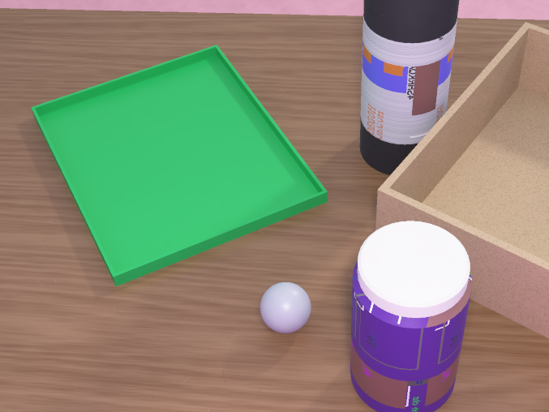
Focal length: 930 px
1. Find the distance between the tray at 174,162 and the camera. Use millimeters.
Approx. 867 millimetres.
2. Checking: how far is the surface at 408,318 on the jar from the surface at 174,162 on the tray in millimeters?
Approx. 348 millimetres.
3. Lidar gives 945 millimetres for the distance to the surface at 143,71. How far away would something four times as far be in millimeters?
3780 millimetres.
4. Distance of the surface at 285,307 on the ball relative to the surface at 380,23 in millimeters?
Approx. 236 millimetres.
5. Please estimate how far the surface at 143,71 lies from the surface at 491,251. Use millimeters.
Approx. 423 millimetres.
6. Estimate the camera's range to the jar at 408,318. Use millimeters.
Approx. 589 millimetres.
